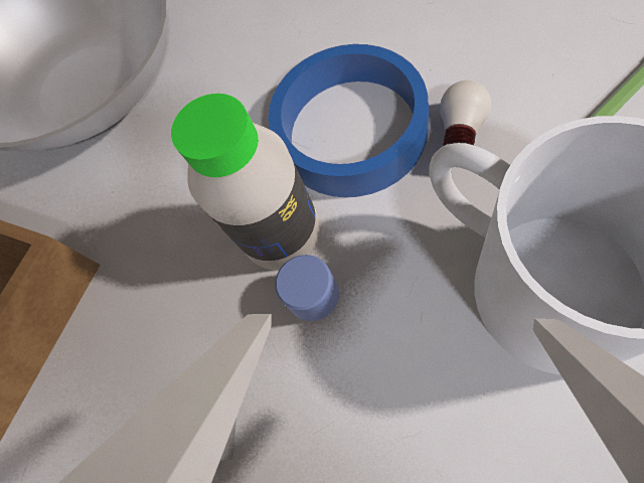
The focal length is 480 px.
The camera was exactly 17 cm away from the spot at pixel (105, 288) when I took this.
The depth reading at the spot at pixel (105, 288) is 17 cm.
